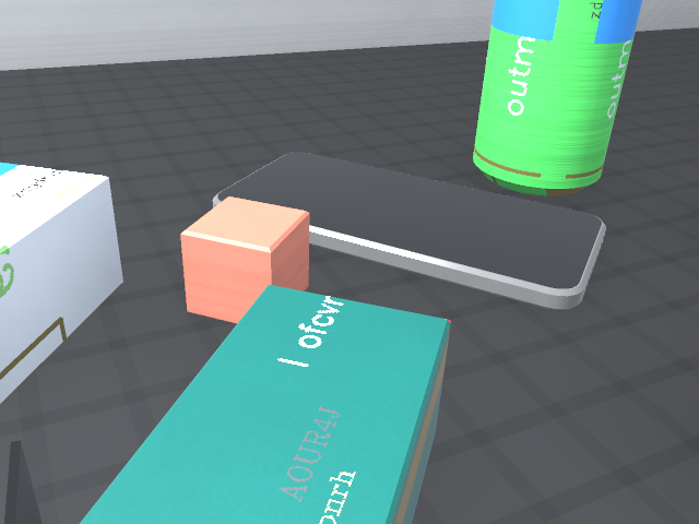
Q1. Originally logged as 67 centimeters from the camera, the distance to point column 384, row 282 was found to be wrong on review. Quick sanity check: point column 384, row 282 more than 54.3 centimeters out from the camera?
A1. No.

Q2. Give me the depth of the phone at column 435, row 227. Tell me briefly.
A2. Around 25.8 centimeters.

